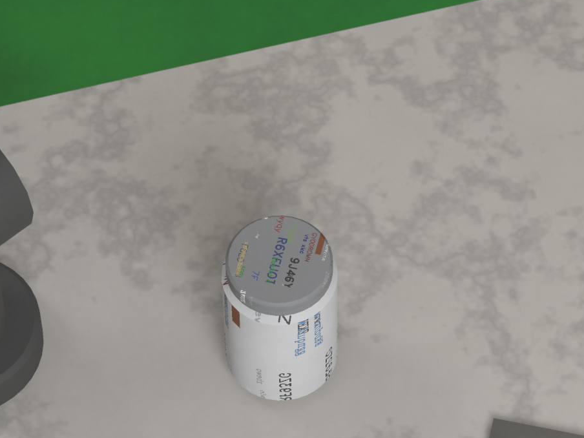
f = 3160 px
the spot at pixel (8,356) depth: 2.14 metres
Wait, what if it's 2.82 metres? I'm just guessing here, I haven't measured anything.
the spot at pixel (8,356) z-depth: 2.14 metres
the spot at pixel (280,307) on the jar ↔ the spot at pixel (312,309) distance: 0.03 metres
